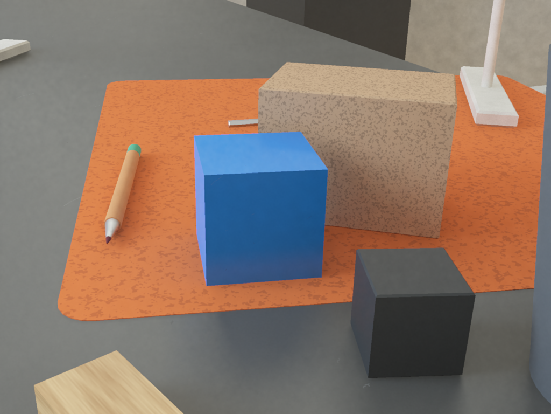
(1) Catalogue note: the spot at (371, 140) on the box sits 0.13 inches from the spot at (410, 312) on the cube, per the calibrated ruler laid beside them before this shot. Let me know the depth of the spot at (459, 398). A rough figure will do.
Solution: 9 inches.
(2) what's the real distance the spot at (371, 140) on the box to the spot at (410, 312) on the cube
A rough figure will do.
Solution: It looks closer to 5 inches, so I'd double-check that 0.13 inches.
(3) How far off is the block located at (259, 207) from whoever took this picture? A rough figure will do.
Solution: 11 inches.
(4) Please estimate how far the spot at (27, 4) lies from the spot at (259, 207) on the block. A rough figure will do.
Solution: 36 inches.
